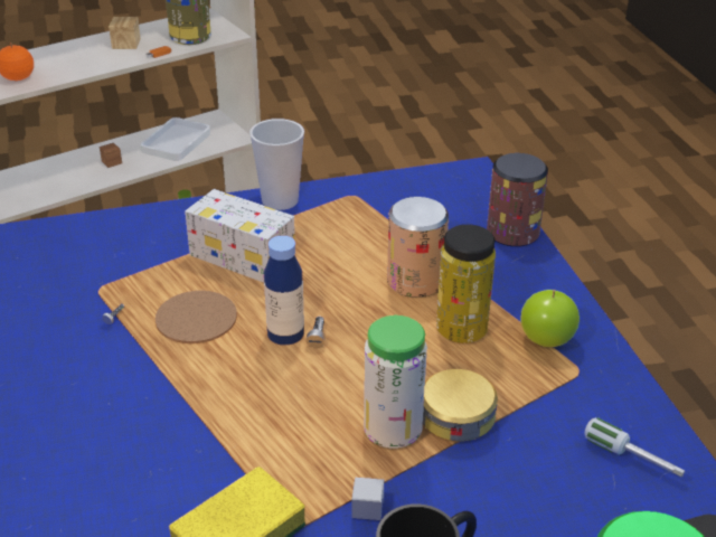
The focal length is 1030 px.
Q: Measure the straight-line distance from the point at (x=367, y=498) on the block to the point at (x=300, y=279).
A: 29.1 cm.
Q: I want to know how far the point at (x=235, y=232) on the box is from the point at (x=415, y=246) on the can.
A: 23.2 cm.
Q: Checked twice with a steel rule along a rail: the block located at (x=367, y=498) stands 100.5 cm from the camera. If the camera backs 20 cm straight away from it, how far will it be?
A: 120.5 cm.
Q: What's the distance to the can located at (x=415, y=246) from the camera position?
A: 125.5 cm.
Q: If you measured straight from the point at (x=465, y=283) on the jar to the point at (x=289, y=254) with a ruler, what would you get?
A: 20.4 cm.
